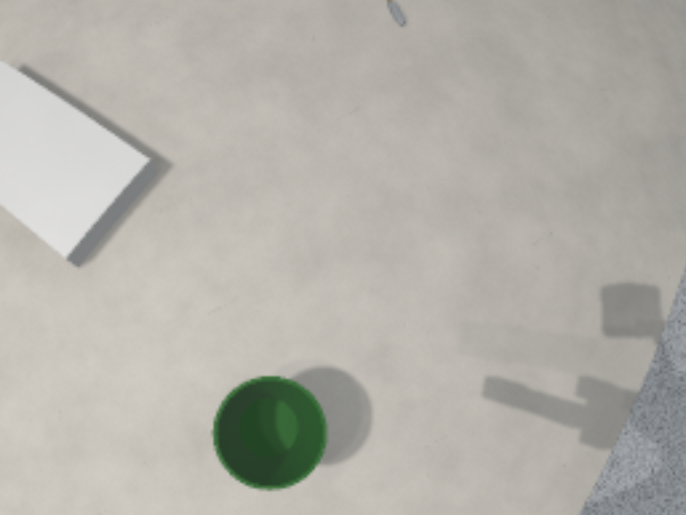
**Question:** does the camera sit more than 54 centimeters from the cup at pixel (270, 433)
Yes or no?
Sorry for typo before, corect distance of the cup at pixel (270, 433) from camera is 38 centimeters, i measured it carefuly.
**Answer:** No

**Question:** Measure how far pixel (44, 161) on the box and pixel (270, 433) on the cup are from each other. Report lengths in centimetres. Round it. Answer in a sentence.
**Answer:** I get 27 centimeters.

